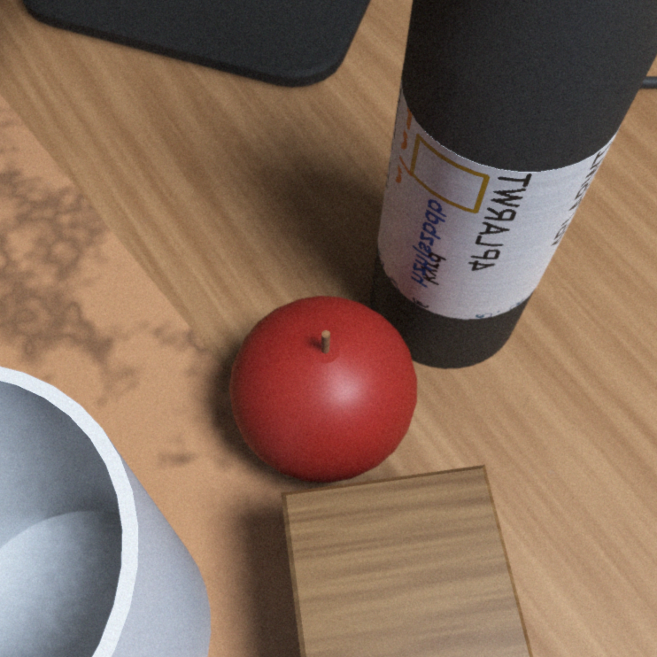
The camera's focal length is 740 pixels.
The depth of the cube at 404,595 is 0.188 metres.
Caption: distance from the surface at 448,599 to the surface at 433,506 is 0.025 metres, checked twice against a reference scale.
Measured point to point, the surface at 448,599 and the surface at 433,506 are 0.025 metres apart.
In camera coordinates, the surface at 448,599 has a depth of 0.192 metres.
